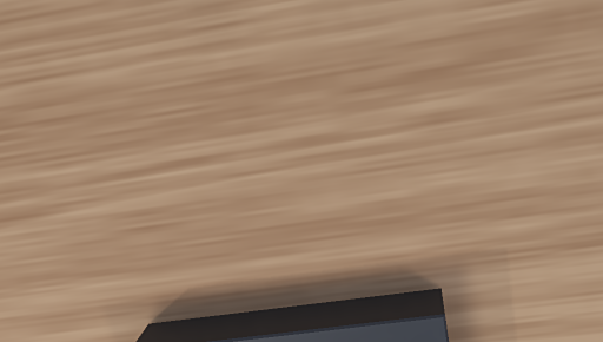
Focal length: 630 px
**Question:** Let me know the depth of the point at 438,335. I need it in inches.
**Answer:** About 8.9 in from the camera.

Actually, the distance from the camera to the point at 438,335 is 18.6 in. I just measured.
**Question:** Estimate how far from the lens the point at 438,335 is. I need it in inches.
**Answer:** 18.6 in, going by the figure you gave.

